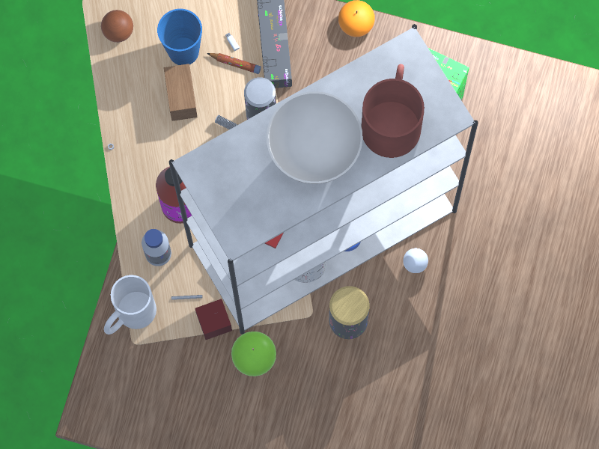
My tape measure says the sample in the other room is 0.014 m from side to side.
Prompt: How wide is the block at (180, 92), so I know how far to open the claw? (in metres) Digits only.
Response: 0.04

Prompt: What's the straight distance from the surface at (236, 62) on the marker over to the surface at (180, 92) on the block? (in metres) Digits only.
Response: 0.12

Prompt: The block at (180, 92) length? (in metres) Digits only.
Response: 0.09

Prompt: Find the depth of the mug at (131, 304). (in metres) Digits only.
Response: 3.6

